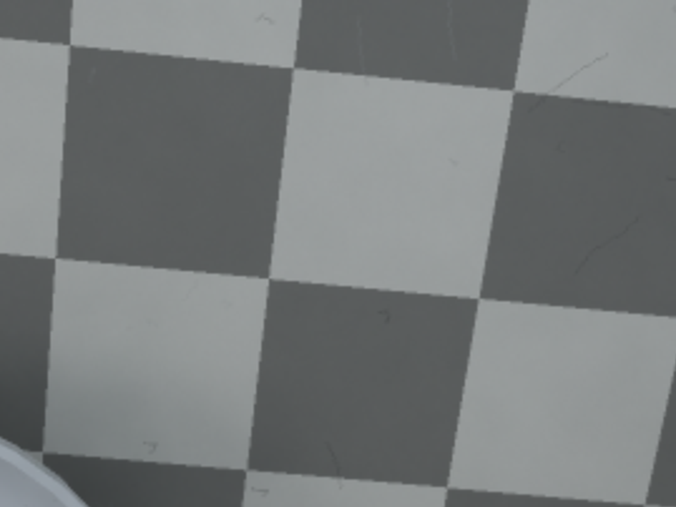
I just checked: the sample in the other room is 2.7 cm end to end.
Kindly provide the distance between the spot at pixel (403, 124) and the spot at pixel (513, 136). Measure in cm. 2.9 cm
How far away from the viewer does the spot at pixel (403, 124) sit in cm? 29.9 cm
